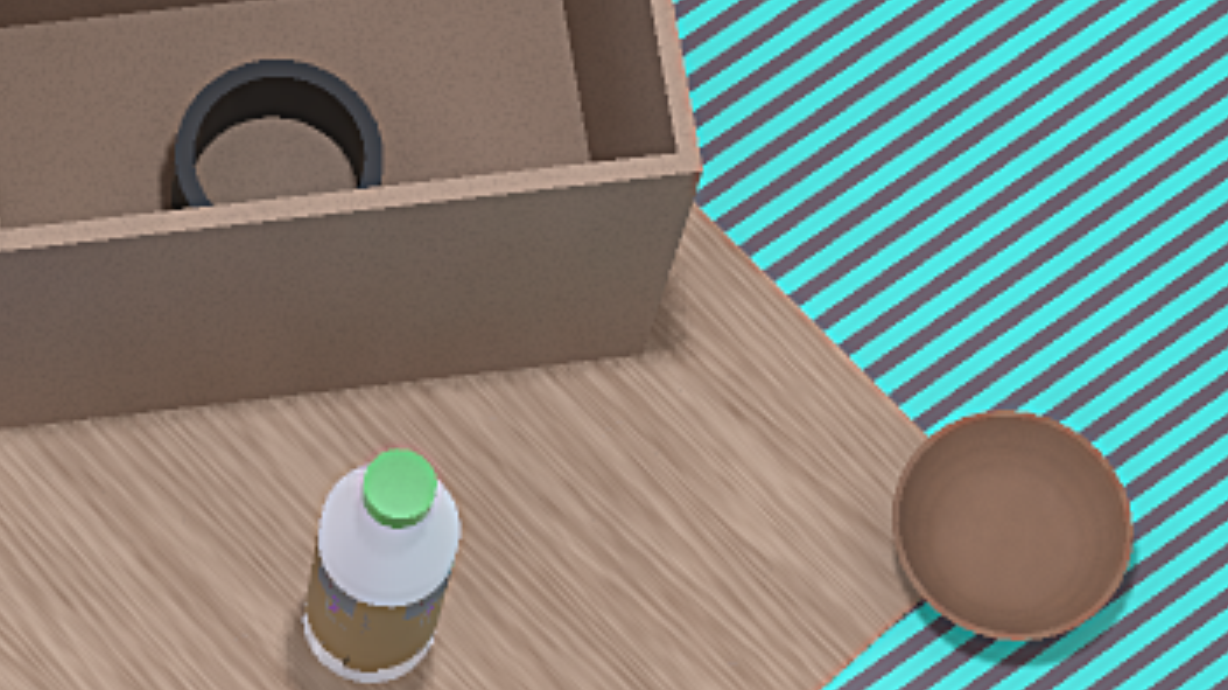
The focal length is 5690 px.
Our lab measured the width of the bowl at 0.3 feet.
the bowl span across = 0.3 feet
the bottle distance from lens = 6.8 feet
